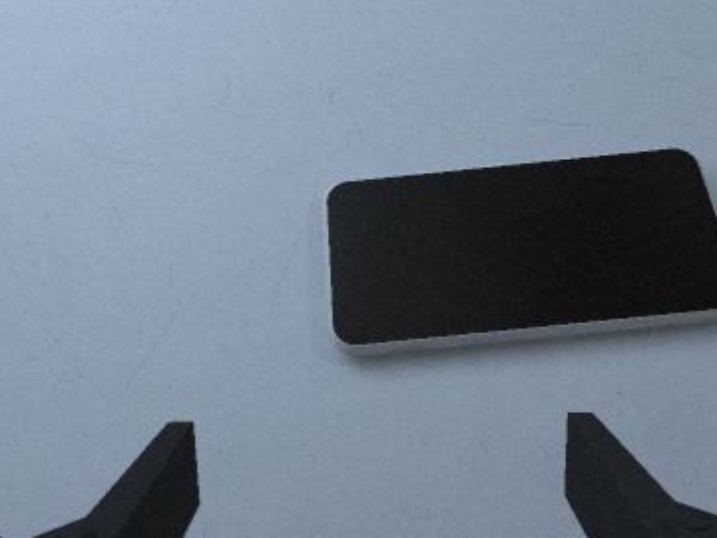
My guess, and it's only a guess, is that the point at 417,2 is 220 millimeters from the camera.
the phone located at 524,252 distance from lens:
247 millimeters
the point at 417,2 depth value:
320 millimeters
